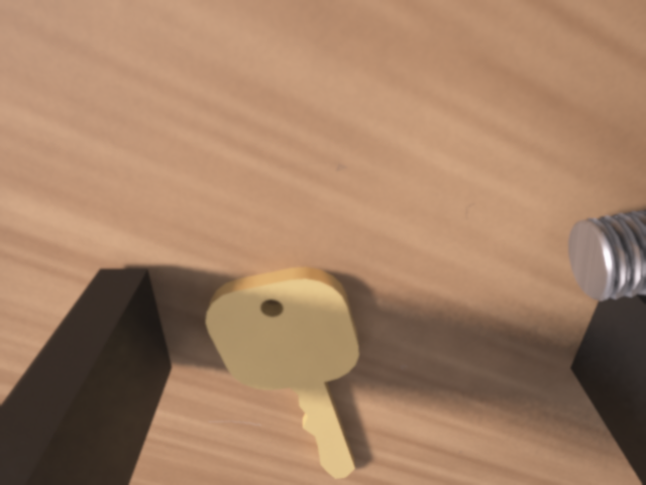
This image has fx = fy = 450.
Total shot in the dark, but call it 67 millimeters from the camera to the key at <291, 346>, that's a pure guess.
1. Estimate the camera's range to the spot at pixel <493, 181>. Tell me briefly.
About 68 millimeters.
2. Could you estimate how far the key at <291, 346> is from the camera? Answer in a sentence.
It's about 81 millimeters away.
